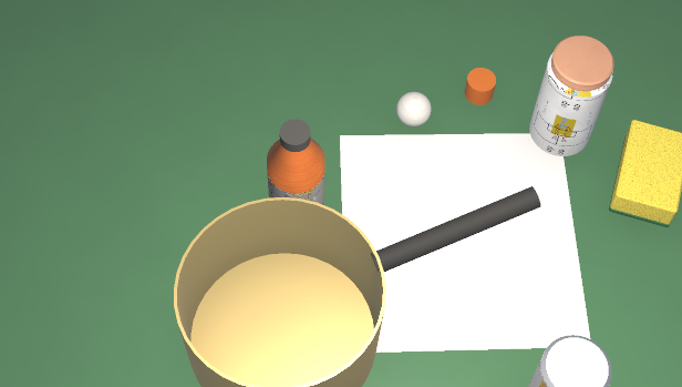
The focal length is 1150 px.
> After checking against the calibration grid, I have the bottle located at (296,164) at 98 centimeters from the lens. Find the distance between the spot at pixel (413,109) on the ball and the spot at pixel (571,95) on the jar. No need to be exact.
Roughly 16 centimeters.
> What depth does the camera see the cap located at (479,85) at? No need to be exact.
Roughly 114 centimeters.
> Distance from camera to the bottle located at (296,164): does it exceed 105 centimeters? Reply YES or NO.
NO.
